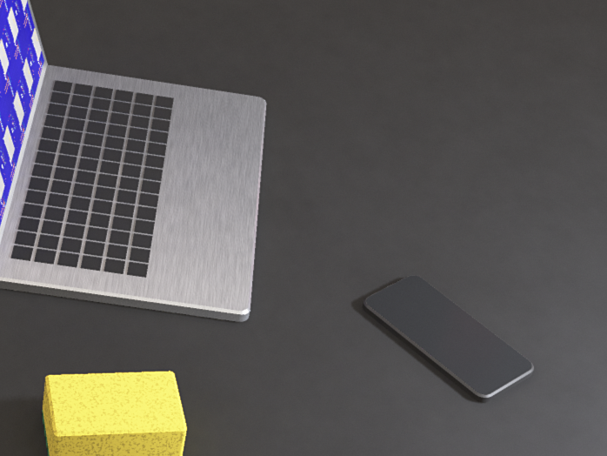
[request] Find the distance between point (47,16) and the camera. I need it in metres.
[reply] 1.75 m
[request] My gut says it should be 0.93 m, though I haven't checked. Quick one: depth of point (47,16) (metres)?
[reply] 1.75 m
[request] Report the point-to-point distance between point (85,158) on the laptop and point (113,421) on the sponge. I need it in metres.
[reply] 0.35 m
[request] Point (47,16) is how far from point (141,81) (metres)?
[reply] 0.15 m
